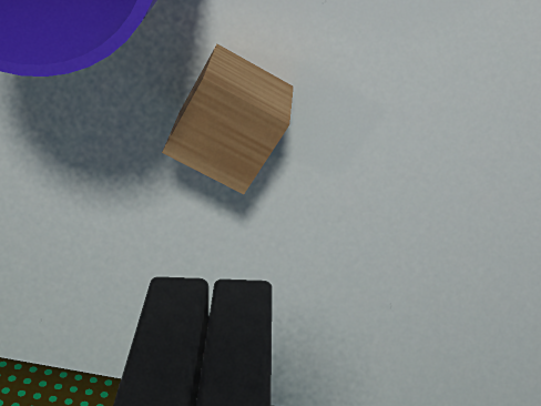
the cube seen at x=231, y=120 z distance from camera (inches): 8.7
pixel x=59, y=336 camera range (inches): 12.8
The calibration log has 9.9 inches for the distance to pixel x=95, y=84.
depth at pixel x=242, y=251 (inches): 11.4
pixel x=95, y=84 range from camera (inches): 9.9
